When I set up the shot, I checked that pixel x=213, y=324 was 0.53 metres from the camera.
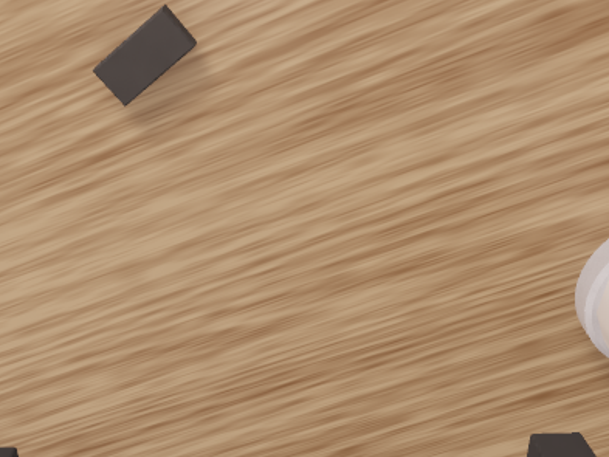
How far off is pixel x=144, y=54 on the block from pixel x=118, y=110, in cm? 4.3
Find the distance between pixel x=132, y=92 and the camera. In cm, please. 44.8
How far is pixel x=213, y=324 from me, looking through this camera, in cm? 53
